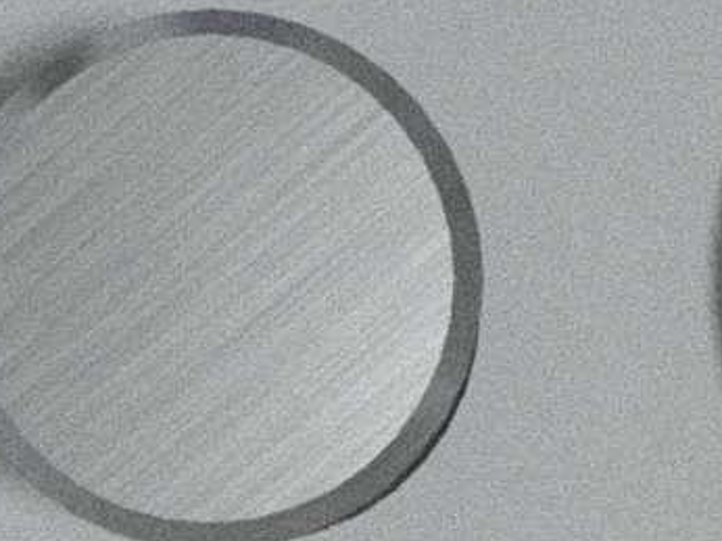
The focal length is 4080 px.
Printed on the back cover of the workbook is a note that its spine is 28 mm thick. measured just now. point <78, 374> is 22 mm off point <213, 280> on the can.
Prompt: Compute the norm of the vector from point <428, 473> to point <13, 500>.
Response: About 67 mm

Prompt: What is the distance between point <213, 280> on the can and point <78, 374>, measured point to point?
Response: 22 mm

